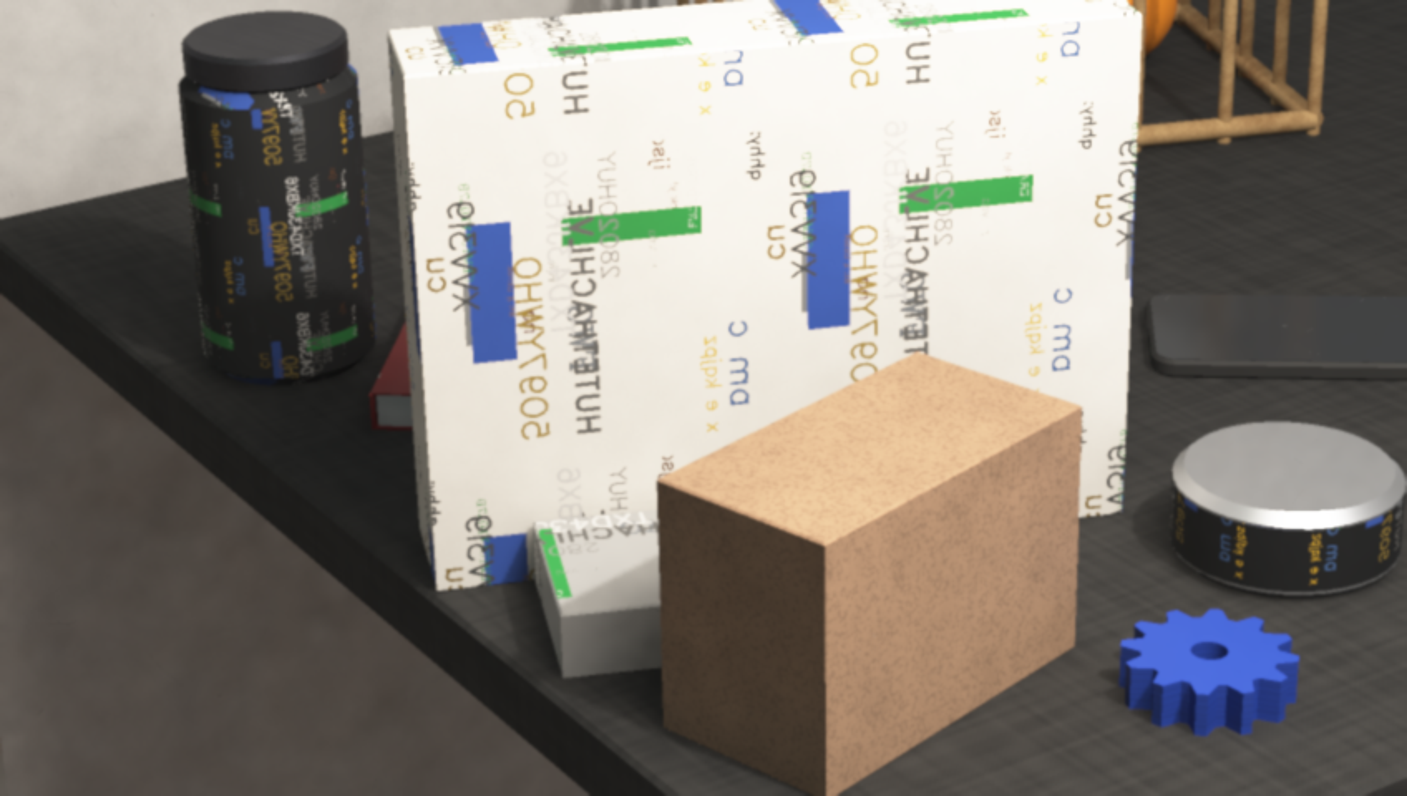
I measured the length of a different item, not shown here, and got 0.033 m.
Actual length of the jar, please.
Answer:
0.156 m.
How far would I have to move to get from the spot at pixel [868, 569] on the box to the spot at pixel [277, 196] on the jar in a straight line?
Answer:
0.391 m.
